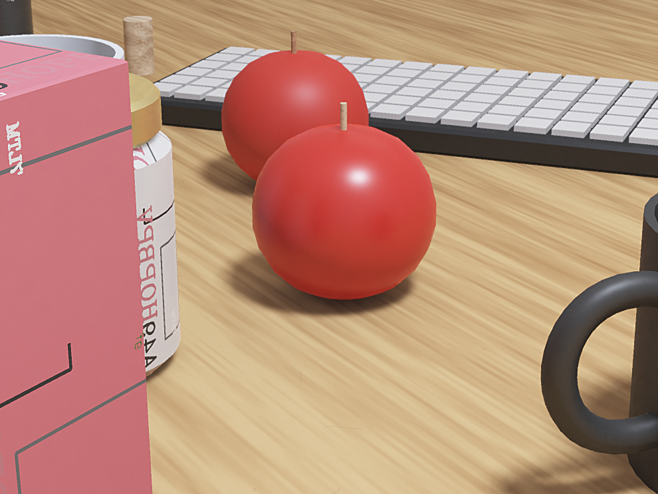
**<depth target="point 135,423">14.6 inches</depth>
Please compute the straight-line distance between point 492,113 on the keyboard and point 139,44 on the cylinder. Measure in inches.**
8.9 inches

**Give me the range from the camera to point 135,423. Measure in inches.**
14.6 inches

